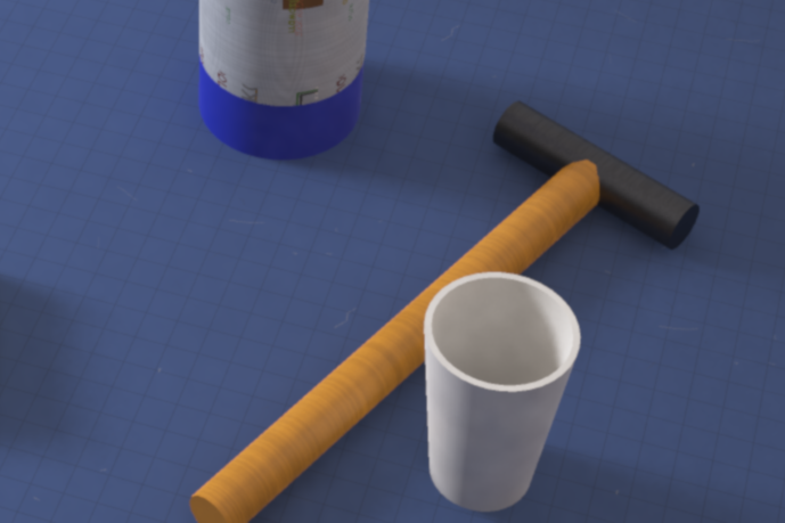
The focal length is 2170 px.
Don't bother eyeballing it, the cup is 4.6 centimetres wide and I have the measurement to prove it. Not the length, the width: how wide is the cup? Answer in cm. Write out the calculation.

True size ≈ 4.6 cm (from the question)
Answer: 4.6 cm
